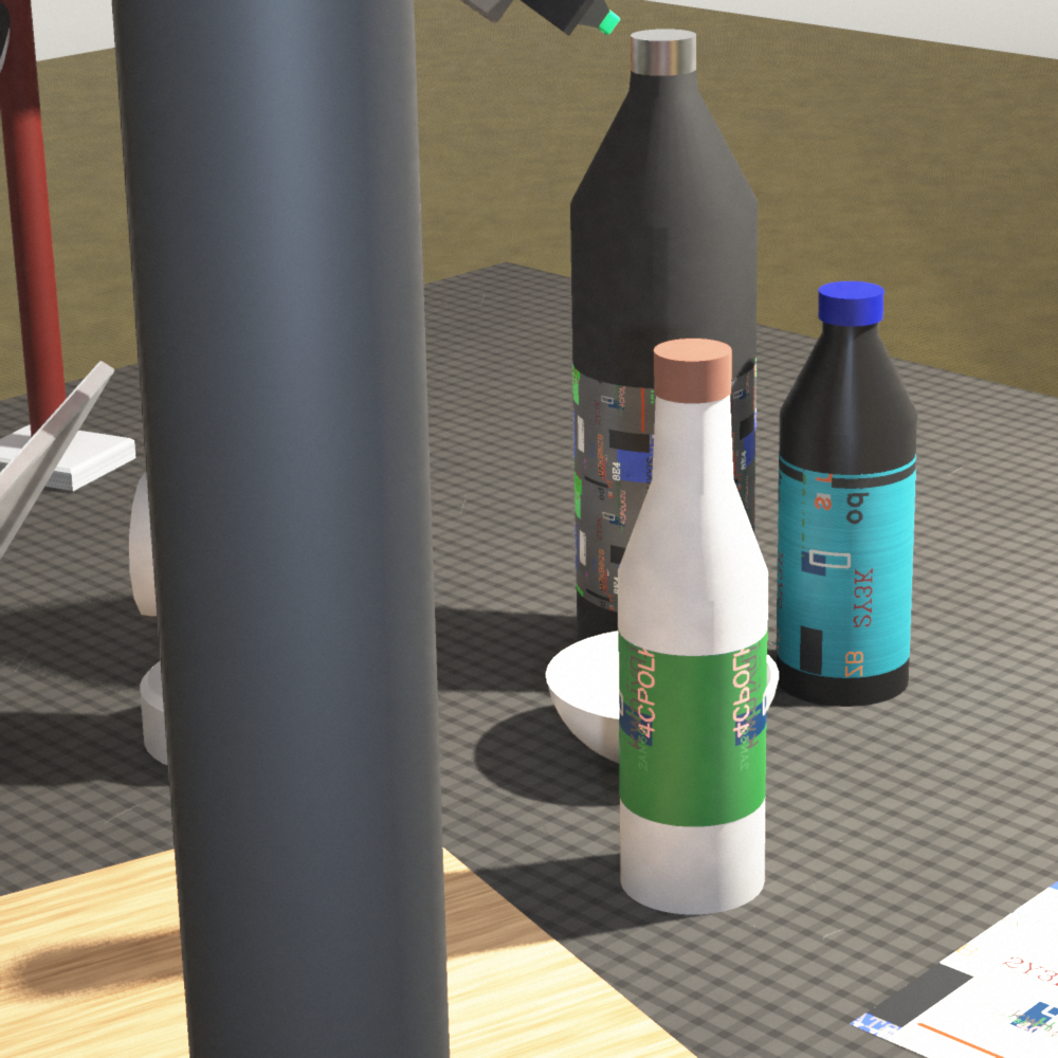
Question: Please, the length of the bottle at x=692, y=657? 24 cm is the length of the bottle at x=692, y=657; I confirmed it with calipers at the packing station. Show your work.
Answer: True size = 24.0 cm (as stated)
No estimate is needed, so the answer is 24.0 cm.
